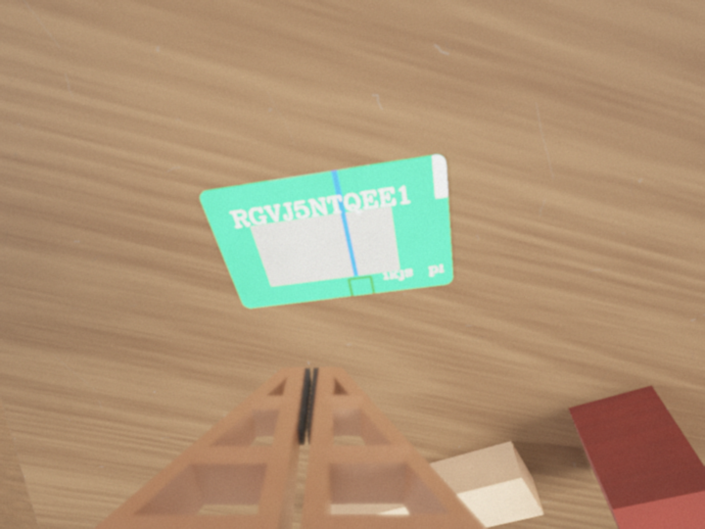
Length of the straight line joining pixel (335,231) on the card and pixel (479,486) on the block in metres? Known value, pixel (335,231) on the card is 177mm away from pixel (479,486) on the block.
0.177 meters

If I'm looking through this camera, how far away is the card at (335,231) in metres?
approx. 0.19 meters

